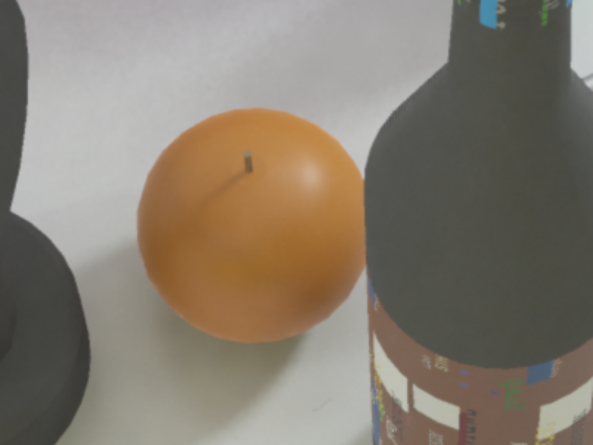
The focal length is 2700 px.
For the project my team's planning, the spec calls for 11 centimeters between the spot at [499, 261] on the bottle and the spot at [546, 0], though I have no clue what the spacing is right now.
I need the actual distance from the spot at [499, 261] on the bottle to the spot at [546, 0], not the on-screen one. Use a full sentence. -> As the crow flies, the spot at [499, 261] on the bottle to the spot at [546, 0] is 9.6 centimeters.
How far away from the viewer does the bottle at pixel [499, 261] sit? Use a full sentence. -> The depth of the bottle at pixel [499, 261] is 70.2 centimeters.
